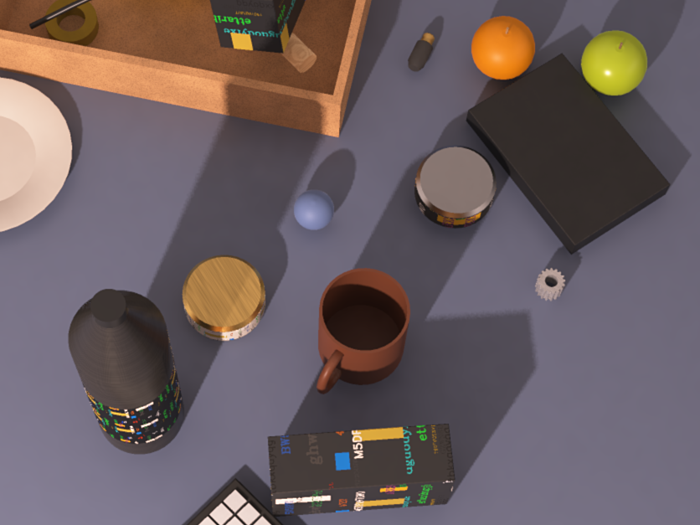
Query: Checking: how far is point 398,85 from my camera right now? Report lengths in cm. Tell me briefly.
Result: About 180 cm from the camera.
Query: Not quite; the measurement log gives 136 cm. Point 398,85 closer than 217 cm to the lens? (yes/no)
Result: yes
